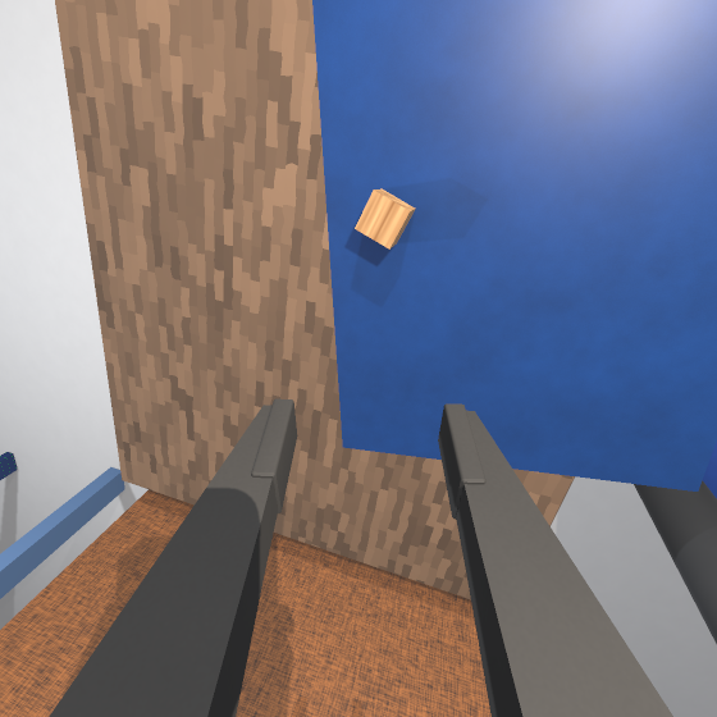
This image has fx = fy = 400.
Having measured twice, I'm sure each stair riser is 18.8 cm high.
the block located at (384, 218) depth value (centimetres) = 32.4
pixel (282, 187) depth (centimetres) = 36.9
